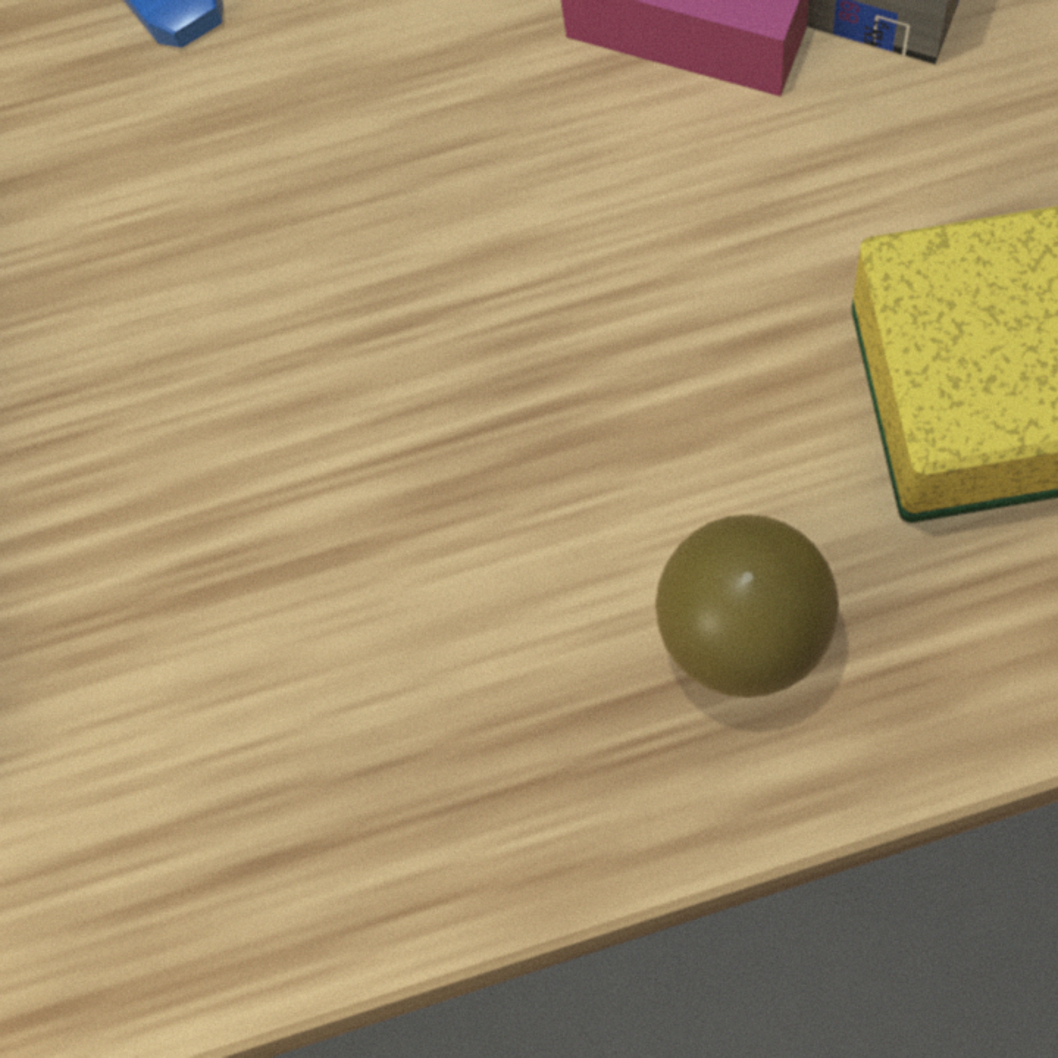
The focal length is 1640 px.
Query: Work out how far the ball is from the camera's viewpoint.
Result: ~0.337 m
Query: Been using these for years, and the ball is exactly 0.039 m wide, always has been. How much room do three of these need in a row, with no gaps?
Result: 0.117 m
